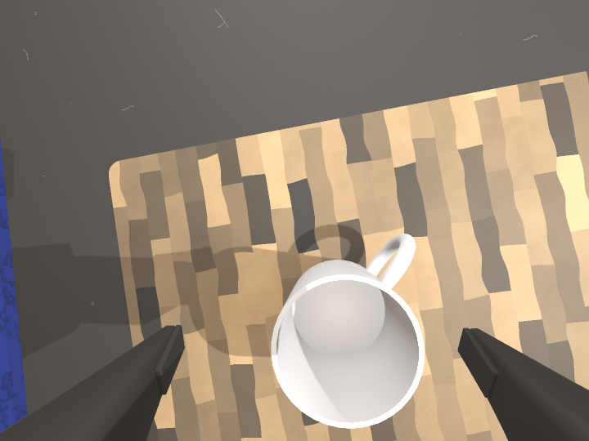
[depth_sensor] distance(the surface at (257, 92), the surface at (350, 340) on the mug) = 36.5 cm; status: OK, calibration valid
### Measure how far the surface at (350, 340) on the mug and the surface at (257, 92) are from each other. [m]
0.365m

